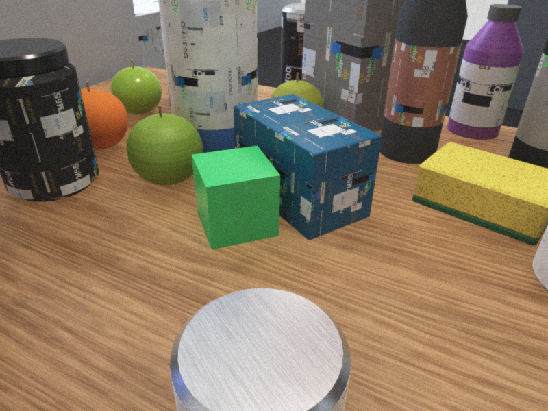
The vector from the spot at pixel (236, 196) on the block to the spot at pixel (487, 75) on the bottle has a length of 328 mm.
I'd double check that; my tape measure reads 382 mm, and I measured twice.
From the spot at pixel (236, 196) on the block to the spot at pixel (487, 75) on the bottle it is 382 mm.
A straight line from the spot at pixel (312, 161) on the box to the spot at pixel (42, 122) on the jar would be 249 mm long.
